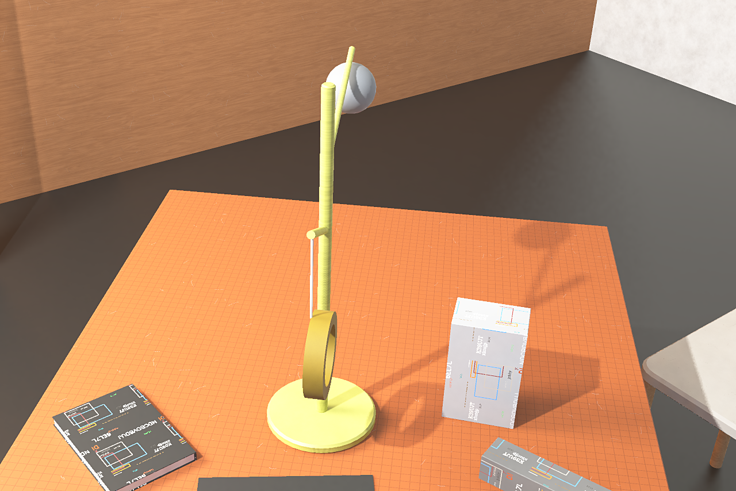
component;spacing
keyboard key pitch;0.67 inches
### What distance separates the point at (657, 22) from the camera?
176.5 inches

